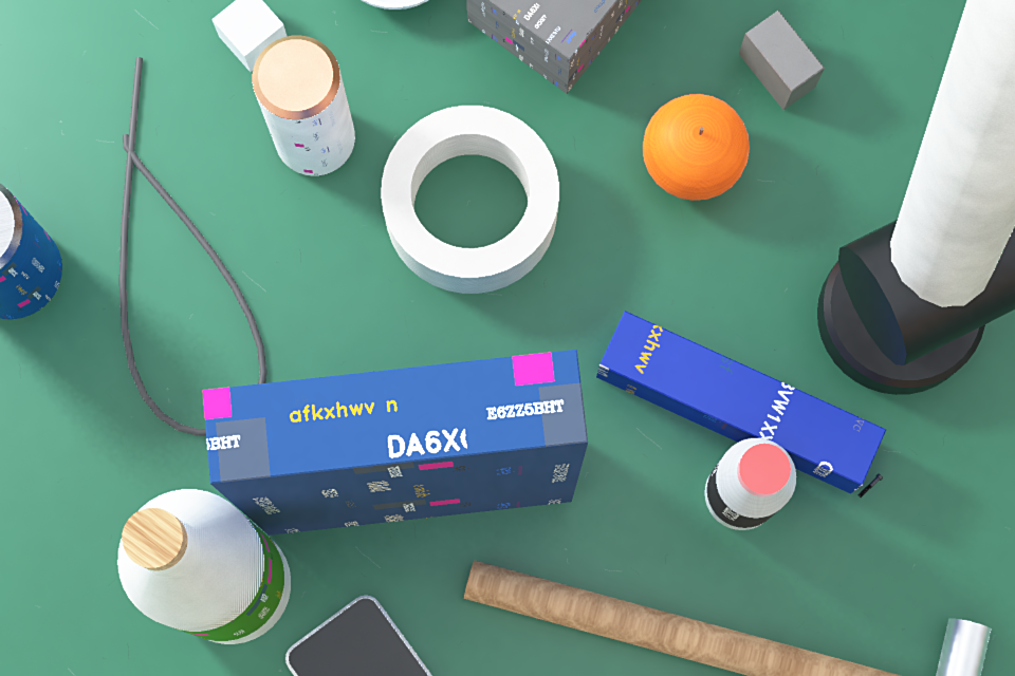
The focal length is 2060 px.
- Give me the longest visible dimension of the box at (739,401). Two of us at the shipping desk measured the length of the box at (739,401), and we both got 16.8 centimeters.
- 16.8 centimeters.
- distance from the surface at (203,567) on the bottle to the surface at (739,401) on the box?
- I get 35.3 centimeters.
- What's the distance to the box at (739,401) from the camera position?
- It's 120.9 centimeters away.
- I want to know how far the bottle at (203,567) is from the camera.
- 101.5 centimeters from the camera.
